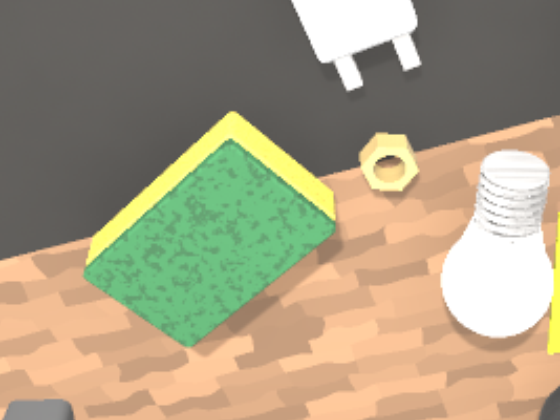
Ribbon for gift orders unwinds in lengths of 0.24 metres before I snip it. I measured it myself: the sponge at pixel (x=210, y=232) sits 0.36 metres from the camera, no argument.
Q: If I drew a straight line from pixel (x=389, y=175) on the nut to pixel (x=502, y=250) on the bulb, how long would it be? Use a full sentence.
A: Measured in 3D, the distance from pixel (x=389, y=175) on the nut to pixel (x=502, y=250) on the bulb is 0.05 metres.
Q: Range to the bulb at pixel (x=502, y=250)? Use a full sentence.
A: The bulb at pixel (x=502, y=250) has a depth from the camera of 0.35 metres.
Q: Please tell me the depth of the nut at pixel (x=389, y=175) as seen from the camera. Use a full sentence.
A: Measured from the camera, the nut at pixel (x=389, y=175) is 0.37 metres away.
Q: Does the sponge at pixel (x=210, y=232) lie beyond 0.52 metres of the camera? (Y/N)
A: N
